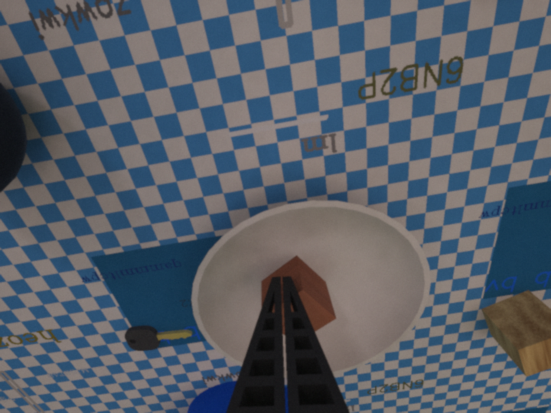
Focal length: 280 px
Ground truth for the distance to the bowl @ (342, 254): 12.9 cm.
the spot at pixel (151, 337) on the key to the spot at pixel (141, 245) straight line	5.7 cm
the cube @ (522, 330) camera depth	13.7 cm
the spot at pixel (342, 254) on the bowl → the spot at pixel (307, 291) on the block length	2.8 cm
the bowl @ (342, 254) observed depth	12.9 cm
